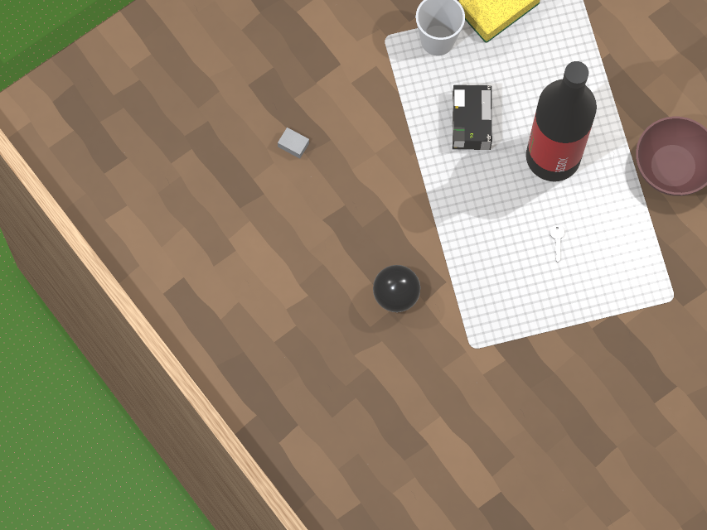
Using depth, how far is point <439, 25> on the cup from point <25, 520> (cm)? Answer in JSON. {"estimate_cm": 111}
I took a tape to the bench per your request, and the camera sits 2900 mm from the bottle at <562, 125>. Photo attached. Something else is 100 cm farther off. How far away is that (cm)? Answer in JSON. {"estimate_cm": 390}
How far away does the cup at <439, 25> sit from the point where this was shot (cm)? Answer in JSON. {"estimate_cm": 315}
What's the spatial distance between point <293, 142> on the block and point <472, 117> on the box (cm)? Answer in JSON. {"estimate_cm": 24}
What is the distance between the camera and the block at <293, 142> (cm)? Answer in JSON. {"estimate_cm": 308}
